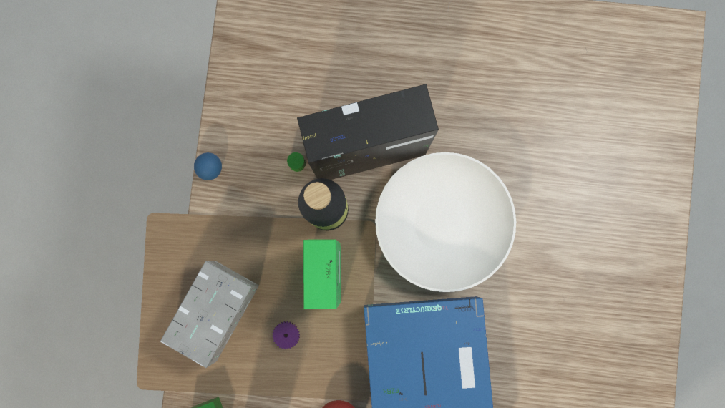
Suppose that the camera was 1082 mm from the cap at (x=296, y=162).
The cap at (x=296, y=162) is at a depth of 1082 mm.
